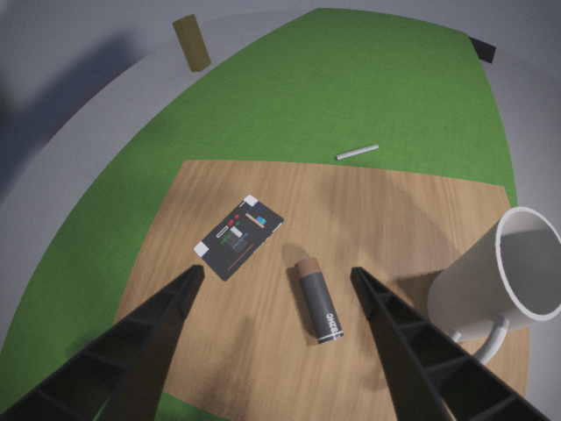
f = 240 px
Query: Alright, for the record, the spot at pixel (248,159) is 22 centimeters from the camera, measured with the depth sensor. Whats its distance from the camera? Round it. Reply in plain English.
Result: The depth is 22 centimeters.
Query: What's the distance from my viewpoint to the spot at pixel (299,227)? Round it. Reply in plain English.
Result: It's 17 centimeters away.
